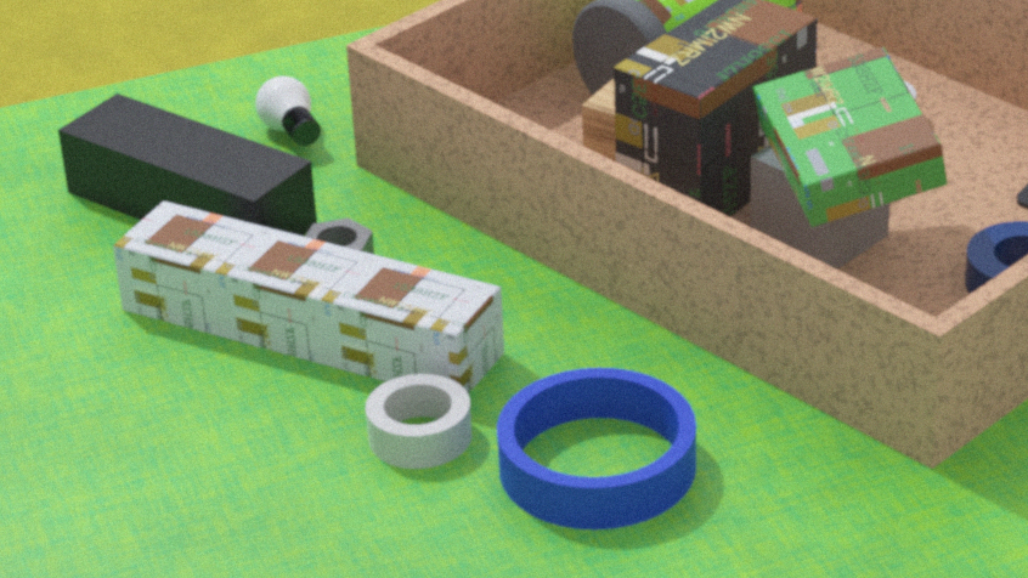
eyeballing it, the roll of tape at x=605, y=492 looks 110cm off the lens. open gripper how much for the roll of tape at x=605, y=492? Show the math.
Depth ≈ 120.7 cm
Edge pixels: (498, 448), (695, 448)
Size in the image = 695 − 498 = 197 px
Focal length ≈ 2670 px
Physical size = depth × size in the image ÷ focal length = 120.7 × 197 ÷ 2670 = 8.9 cm
